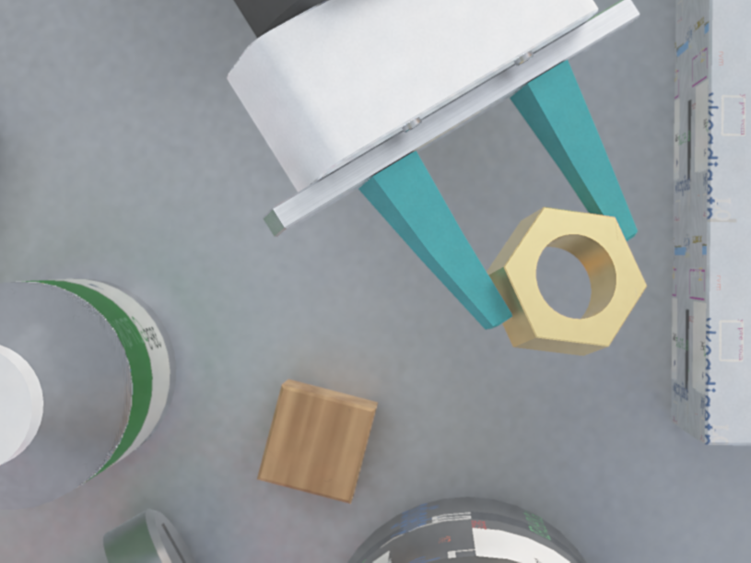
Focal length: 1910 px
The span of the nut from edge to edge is 34 millimetres.
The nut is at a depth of 470 millimetres.
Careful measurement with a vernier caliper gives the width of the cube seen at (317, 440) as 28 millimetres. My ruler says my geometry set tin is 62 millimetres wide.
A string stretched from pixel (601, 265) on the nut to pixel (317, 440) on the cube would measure 128 millimetres.
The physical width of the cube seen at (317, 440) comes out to 28 millimetres.
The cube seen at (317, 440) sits 547 millimetres from the camera.
